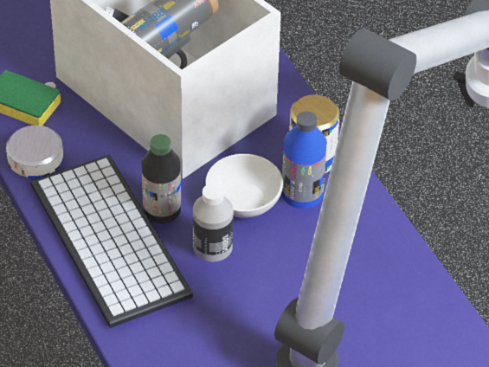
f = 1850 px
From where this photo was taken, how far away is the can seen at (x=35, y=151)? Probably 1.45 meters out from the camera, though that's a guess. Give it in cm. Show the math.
True size: about 8.4 cm
Opposite edges: (7, 151), (62, 151)
Apparent size = 62 - 7 = 55 px
Depth = focal length * true size / apparent size = 1850 * 8.4 / 55 = 282.5 cm
